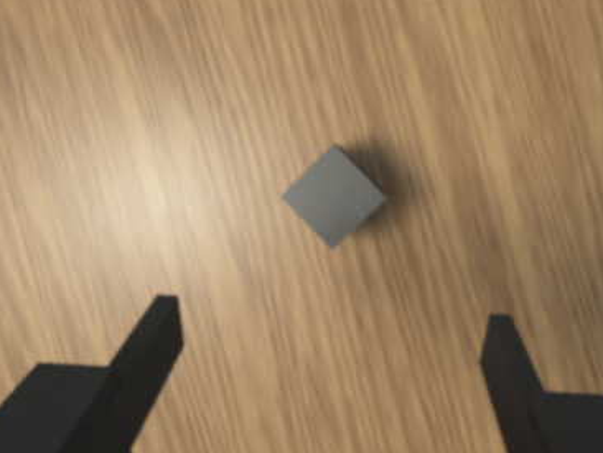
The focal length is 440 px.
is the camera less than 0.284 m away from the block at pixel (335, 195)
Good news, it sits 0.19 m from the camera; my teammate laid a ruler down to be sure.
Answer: Yes
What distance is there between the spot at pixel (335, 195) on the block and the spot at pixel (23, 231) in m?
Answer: I get 0.18 m.
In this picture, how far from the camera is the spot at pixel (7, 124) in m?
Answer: The depth is 0.256 m.
